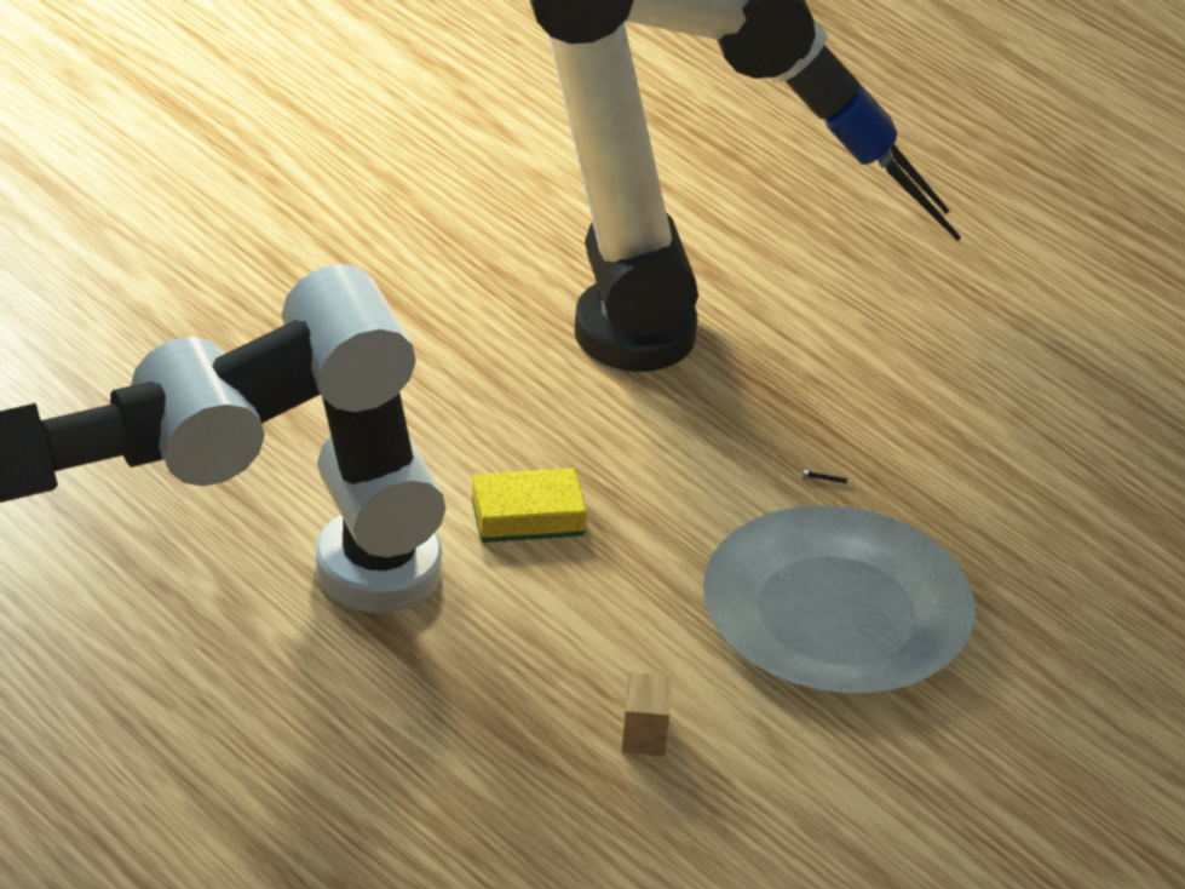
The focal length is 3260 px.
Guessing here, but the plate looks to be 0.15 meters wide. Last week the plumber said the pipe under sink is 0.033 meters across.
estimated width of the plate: 0.27 meters.
